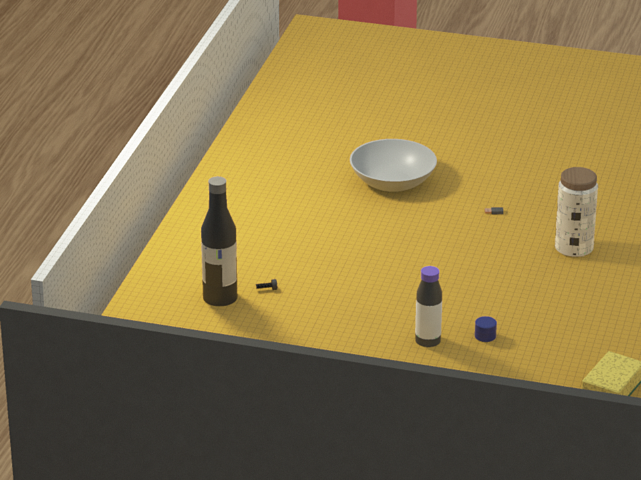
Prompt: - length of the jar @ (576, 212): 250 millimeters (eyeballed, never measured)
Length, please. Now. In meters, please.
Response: 0.16 meters

